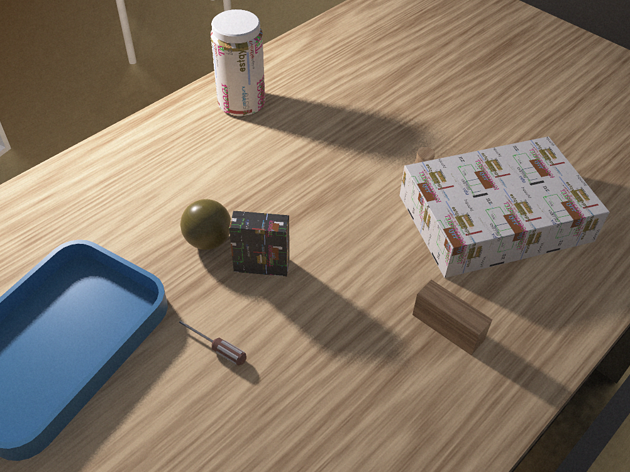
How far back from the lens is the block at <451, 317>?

roughly 80 centimetres

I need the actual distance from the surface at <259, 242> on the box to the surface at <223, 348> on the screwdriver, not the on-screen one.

roughly 14 centimetres

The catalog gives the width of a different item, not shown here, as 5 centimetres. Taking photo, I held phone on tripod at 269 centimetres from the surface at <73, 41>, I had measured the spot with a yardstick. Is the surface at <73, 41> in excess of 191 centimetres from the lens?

yes

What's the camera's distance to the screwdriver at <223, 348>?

roughly 79 centimetres

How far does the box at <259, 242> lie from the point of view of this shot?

roughly 84 centimetres

